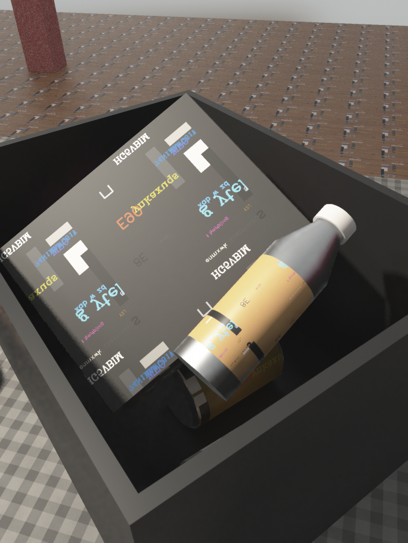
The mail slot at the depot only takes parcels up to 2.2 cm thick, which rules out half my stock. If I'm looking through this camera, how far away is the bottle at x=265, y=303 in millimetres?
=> Approximately 334 millimetres.
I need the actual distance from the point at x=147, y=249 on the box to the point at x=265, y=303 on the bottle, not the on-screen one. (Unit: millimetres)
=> Approximately 122 millimetres.
